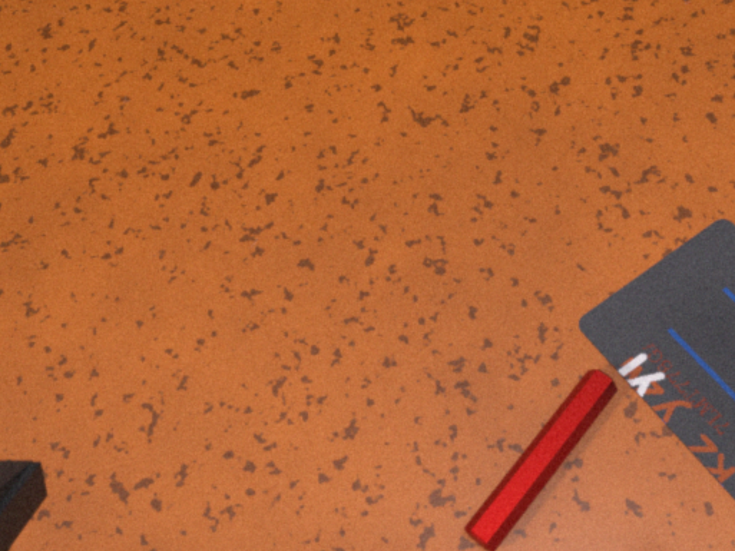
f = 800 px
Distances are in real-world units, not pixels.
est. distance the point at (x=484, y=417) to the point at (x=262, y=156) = 107 millimetres.
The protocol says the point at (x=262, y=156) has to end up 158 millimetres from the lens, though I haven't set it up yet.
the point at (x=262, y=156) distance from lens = 248 millimetres.
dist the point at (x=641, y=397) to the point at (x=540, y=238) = 53 millimetres.
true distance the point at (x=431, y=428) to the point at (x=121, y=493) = 79 millimetres.
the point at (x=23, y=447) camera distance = 213 millimetres.
